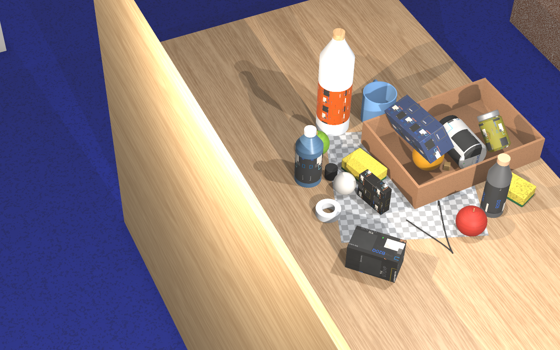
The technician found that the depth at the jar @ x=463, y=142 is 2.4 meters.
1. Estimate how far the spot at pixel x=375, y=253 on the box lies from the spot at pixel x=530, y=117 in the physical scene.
1.55 meters
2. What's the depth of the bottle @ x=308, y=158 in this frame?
2.33 meters
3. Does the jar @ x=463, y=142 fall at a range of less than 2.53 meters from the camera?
yes
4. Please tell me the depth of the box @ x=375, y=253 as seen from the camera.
2.18 meters
